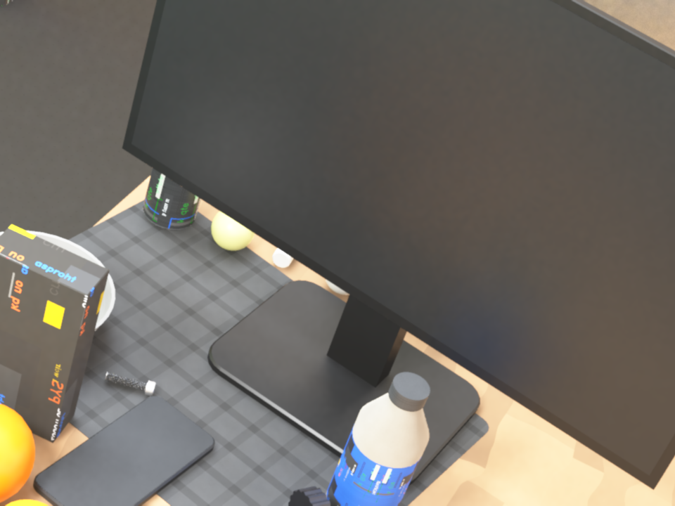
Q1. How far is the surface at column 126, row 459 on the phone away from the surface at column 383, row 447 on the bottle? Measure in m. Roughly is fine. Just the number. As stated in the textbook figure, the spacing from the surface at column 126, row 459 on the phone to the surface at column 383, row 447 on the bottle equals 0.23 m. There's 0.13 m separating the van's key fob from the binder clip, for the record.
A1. 0.23

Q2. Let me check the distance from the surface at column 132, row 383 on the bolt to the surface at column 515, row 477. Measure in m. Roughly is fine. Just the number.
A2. 0.38

